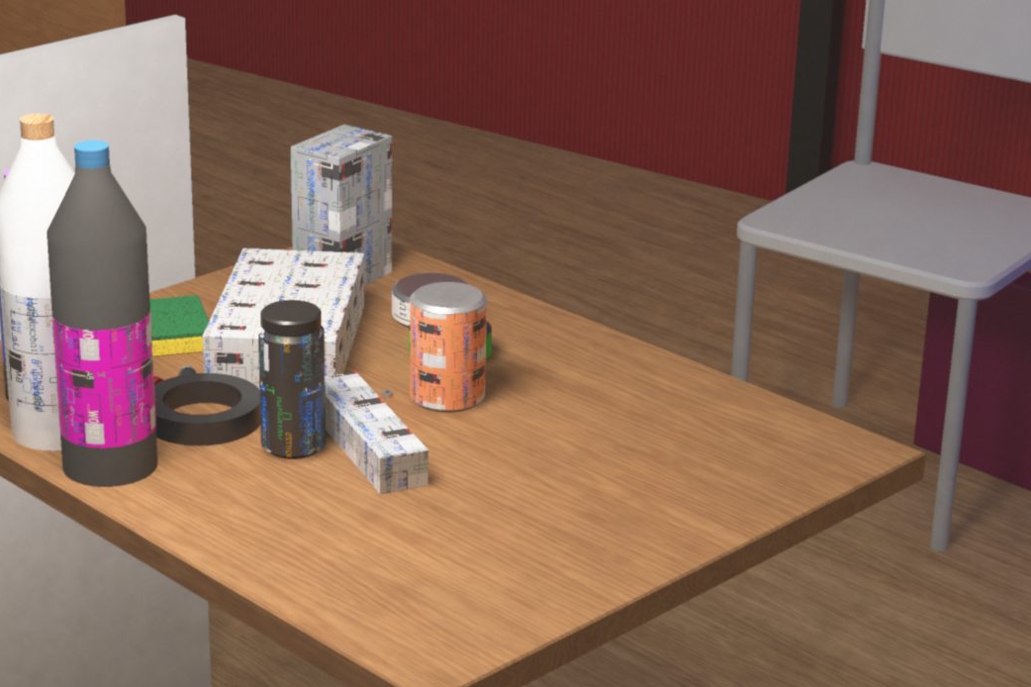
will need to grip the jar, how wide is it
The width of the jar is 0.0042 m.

I think there's been a mix-up: it looks like 0.06 m, not 0.0042 m.

